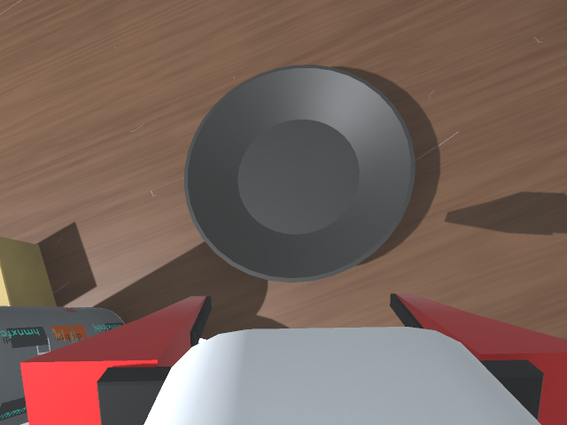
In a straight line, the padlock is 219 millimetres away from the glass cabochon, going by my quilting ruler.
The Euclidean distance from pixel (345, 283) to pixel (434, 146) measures 125 millimetres.
